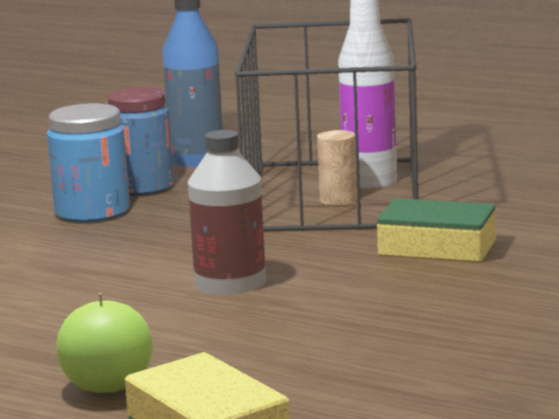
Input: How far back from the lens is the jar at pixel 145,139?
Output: Measured from the camera, the jar at pixel 145,139 is 1.77 m away.
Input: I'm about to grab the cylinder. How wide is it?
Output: The width across the cylinder works out to 0.04 m.
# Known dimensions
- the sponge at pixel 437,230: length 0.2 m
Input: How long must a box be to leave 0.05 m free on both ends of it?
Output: Going by the figure you gave, it's 0.3 m.
